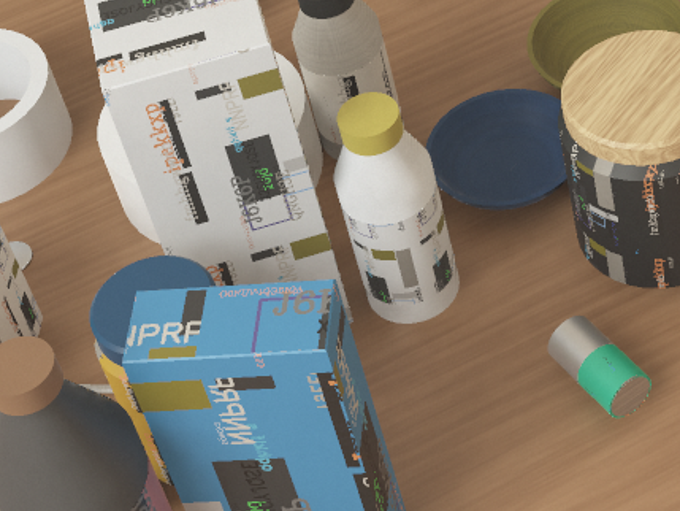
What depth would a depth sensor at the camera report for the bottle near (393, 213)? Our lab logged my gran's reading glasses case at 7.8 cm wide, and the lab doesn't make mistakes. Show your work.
Actual size ≈ 4.6 cm
Opposite edges: (346, 218), (437, 196)
Size in the image = √((437 - 346)² + (218 - 196)²) = 94 px
Focal length ≈ 2140 px
Depth = focal length · actual size / size in the image = 2140 · 4.6 / 94 = 104.7 cm
